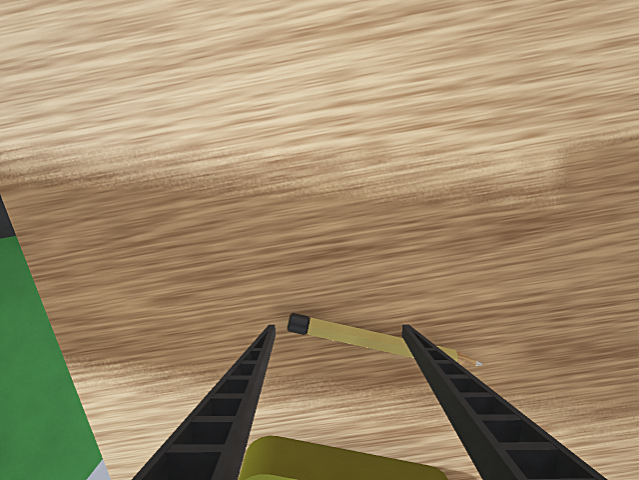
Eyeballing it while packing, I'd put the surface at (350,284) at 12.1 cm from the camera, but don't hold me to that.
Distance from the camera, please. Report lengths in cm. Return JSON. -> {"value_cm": 13.9}
